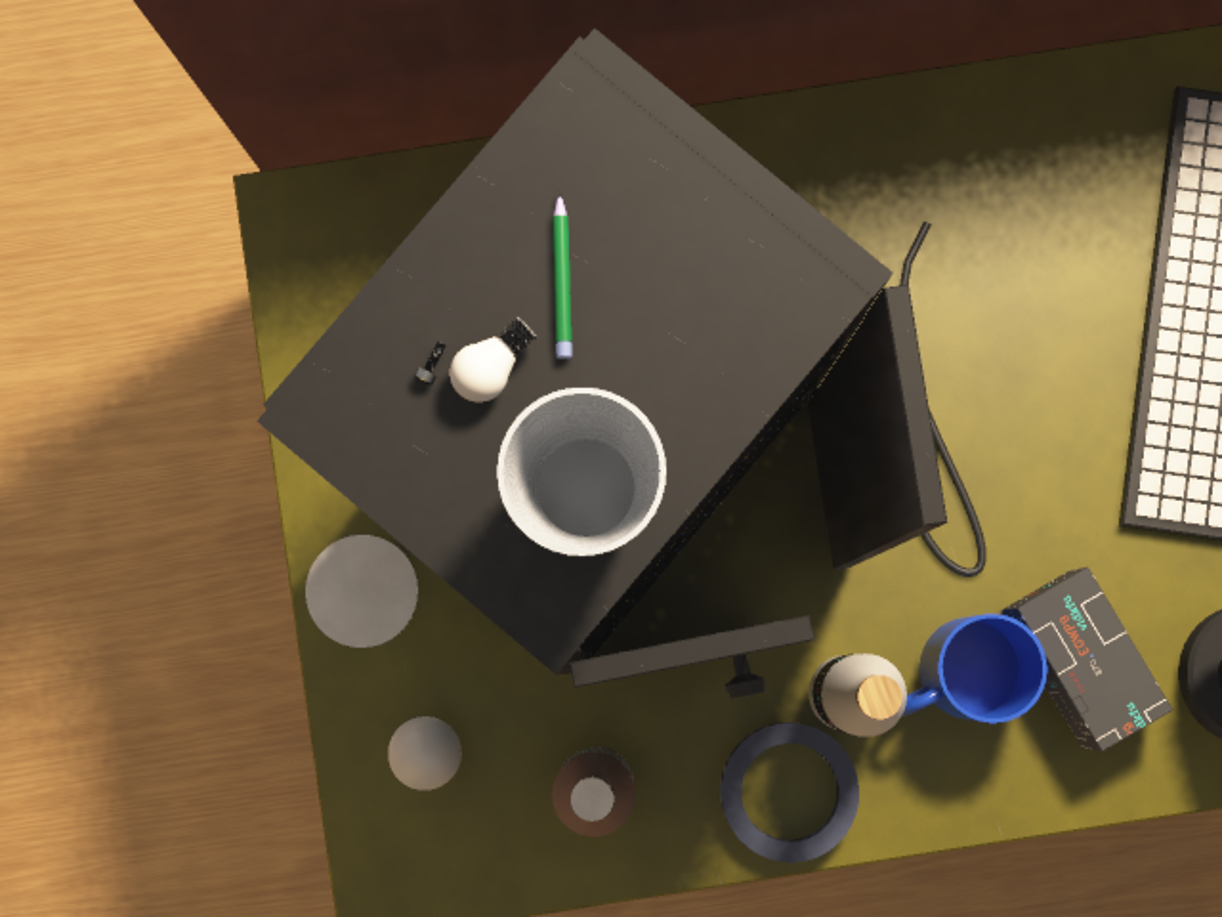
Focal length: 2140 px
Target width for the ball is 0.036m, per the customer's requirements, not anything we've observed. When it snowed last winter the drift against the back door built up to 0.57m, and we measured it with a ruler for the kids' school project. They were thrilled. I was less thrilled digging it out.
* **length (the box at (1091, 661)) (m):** 0.127
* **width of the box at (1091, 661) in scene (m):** 0.074
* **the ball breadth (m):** 0.055
